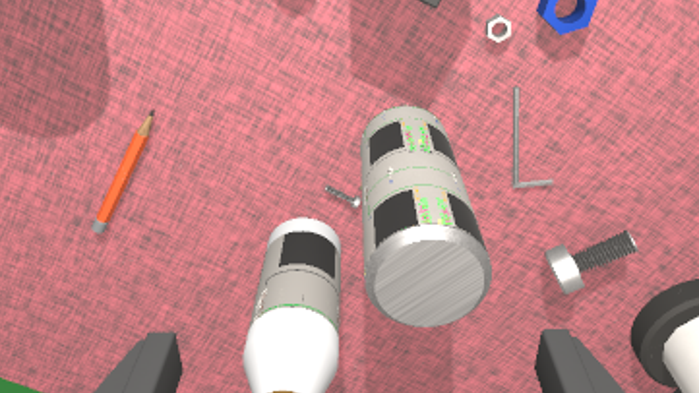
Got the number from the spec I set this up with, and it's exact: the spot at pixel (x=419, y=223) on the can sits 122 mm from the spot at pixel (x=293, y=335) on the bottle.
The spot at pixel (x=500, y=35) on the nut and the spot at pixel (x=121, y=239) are 325 mm apart.
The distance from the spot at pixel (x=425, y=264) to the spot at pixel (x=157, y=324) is 316 mm.
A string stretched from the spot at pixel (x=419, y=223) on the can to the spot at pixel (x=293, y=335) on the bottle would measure 122 mm.
